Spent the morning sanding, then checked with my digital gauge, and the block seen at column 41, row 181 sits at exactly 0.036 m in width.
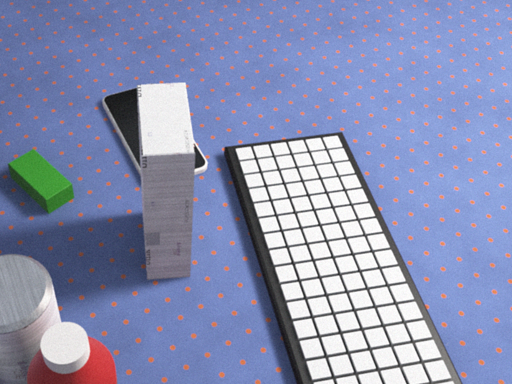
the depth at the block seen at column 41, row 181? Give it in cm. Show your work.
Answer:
Real size = 3.6 cm, as given
Opposite edges: (28, 194), (53, 167)
Apparent size = sqrt((53 - 28)^2 + (194 - 167)^2) = 37 px
Focal length: about 700 px
Depth = focal length * real size / apparent size = 700 * 3.6 / 37 = 68.1 cm
